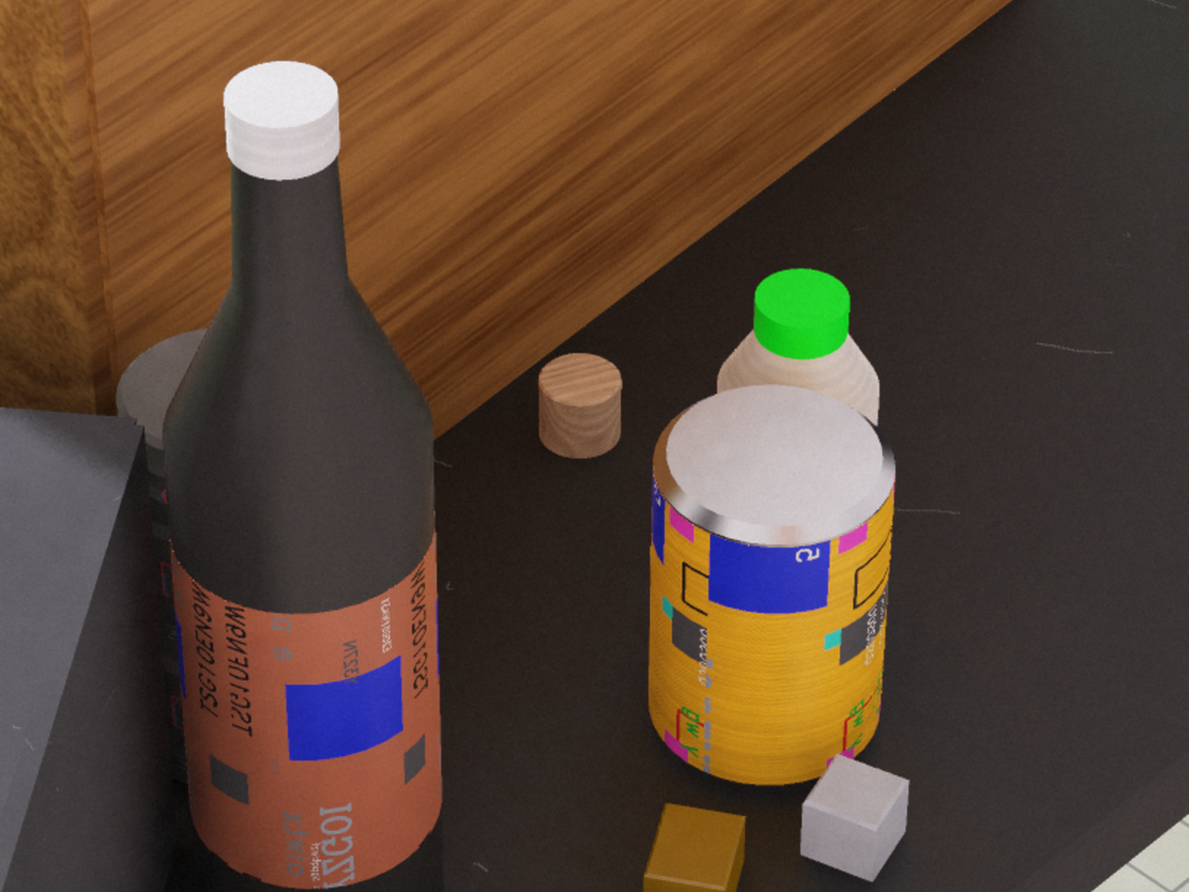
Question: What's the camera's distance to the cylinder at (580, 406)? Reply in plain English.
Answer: The range from the camera to the cylinder at (580, 406) is 142.4 cm.

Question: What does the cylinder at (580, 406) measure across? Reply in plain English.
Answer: The width of the cylinder at (580, 406) is 2.8 cm.

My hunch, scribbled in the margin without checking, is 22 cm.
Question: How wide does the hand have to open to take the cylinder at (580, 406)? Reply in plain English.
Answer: The span of the cylinder at (580, 406) from edge to edge is 2.8 cm.

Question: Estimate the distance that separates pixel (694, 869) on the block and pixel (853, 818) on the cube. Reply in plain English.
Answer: Pixel (694, 869) on the block and pixel (853, 818) on the cube are 5.2 cm apart.

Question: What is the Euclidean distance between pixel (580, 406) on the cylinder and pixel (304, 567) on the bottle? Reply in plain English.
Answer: Pixel (580, 406) on the cylinder and pixel (304, 567) on the bottle are 28.9 cm apart.

